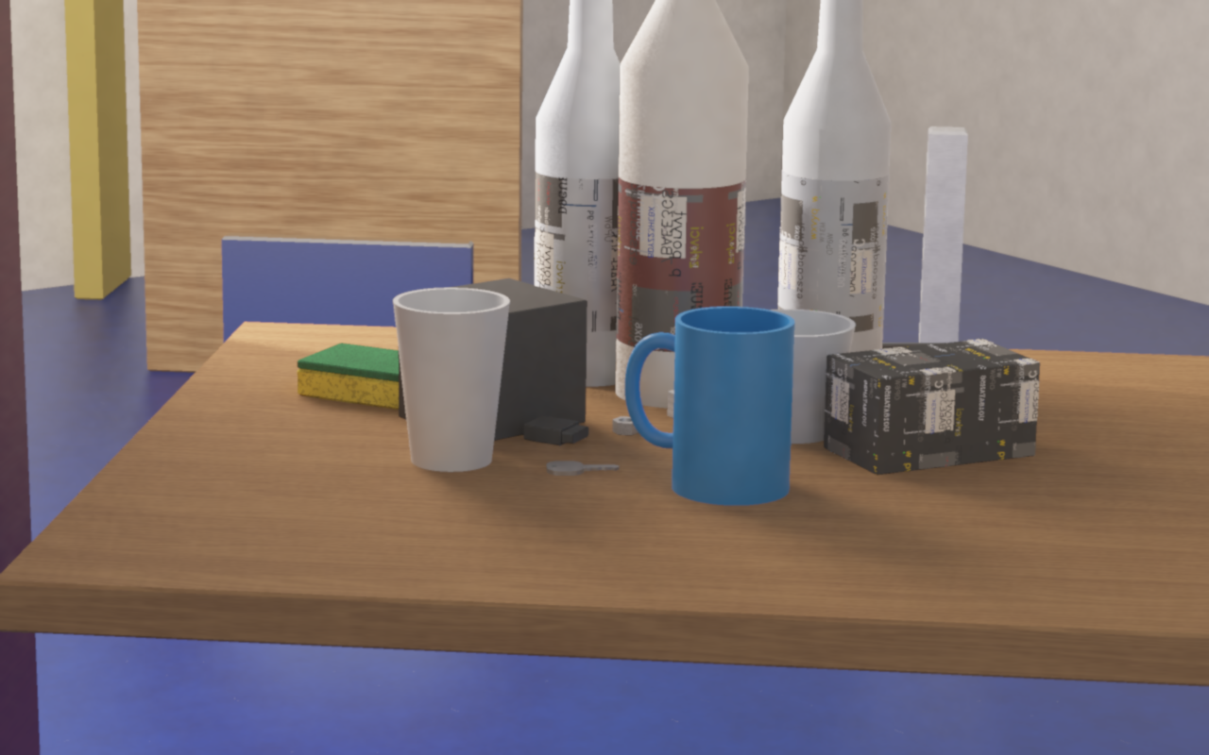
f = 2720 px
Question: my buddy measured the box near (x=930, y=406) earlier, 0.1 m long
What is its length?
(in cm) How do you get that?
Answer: True size ≈ 10.0 cm (given)
No estimate is needed, so the answer is 10.0 cm.
